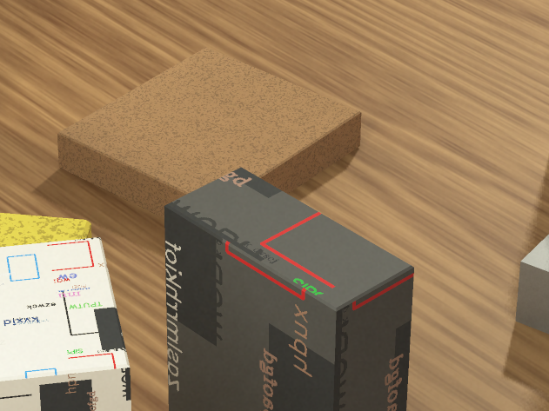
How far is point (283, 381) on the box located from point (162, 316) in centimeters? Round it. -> A string stretched from point (283, 381) on the box to point (162, 316) would measure 24 cm.
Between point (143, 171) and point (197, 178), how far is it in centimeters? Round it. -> Measured in 3D, the distance from point (197, 178) to point (143, 171) is 3 cm.
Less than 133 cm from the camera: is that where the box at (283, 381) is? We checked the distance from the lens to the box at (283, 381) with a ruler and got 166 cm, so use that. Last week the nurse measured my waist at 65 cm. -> no
